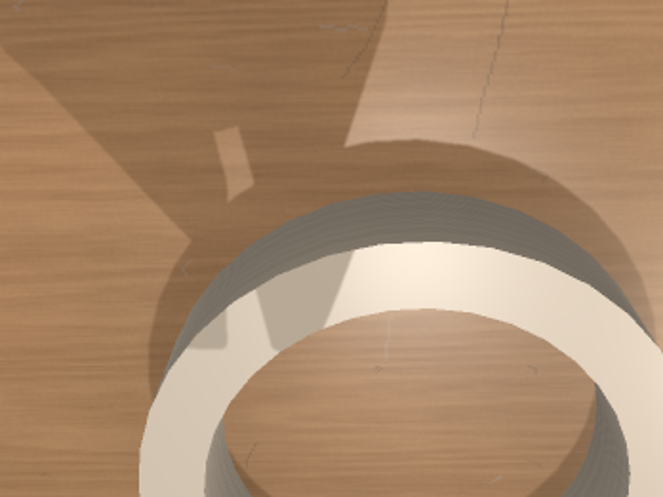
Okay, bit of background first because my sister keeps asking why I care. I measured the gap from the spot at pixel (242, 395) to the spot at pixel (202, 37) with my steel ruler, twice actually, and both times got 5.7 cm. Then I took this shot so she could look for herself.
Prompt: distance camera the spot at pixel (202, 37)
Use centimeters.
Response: 12.2

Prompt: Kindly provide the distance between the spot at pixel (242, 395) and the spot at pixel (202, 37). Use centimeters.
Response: 5.7

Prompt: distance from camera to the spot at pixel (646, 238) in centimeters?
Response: 13.1

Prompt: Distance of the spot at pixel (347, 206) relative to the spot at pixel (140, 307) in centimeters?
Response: 3.7

